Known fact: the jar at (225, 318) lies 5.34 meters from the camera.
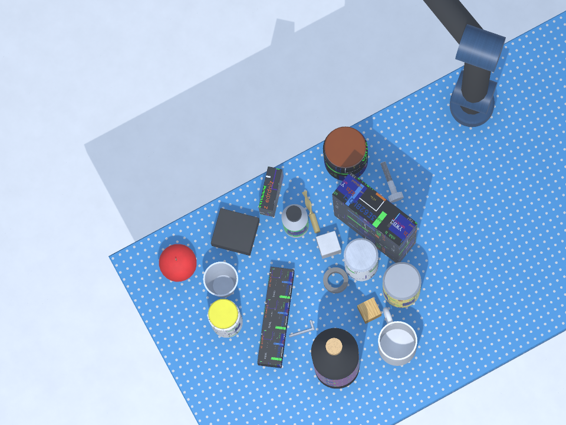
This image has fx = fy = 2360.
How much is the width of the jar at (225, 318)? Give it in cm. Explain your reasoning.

Depth = 534.0 cm (from the question)
Edges: (211, 325), (238, 311)
Size in the image = √((238 − 211)² + (325 − 311)²) = 30 px
Physical size = depth × size in the image ÷ focal length = 534.0 × 30 ÷ 2360 = 6.8 cm
